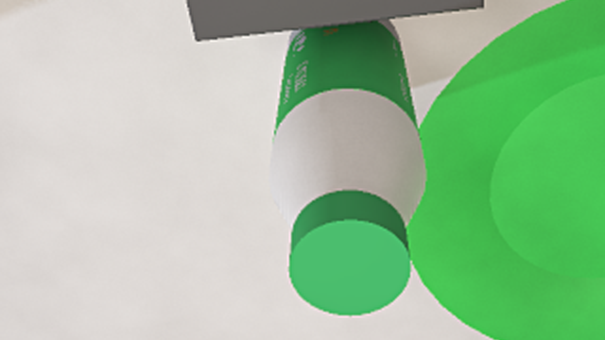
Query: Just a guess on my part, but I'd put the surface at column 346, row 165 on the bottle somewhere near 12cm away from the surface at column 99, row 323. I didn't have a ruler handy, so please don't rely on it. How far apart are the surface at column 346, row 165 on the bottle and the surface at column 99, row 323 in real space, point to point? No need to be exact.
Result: ~23cm
